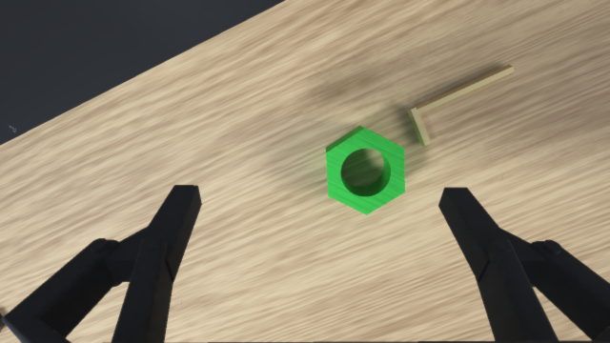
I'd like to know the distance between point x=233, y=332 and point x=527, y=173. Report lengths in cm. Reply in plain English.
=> Straight line: 19.9 centimeters.
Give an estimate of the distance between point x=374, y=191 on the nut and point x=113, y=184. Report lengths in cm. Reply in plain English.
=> ~15 centimeters
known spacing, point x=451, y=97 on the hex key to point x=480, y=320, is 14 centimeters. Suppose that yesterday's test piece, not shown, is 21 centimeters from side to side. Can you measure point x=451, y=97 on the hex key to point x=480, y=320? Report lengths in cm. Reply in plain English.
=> From what you told me, 14 centimeters.
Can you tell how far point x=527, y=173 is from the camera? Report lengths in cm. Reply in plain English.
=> The camera is 18.9 centimeters from point x=527, y=173.
